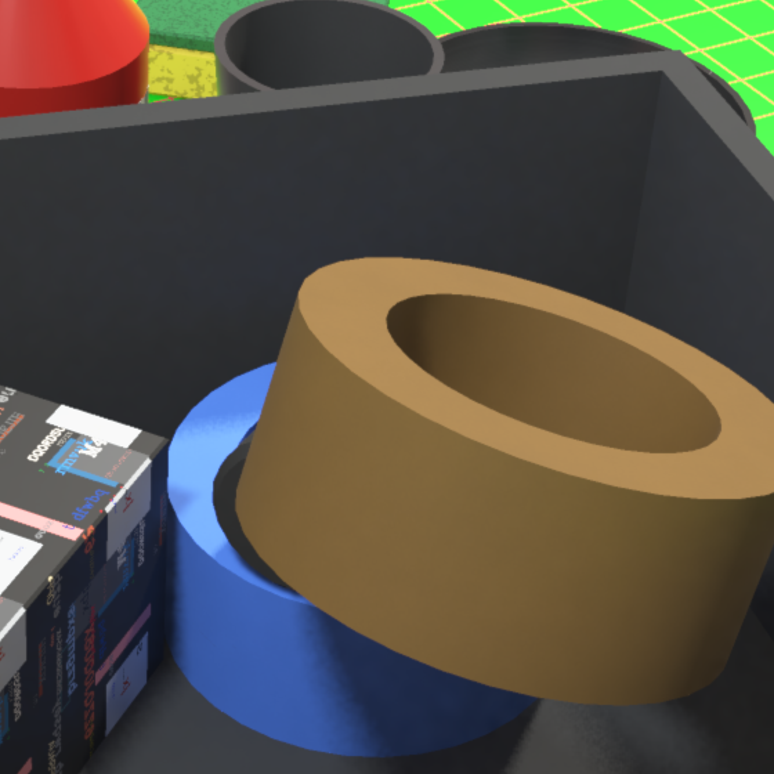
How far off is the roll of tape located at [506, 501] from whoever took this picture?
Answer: 46.4 cm.
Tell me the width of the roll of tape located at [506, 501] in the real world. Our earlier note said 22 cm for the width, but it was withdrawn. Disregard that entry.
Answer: I'd estimate 11 cm.
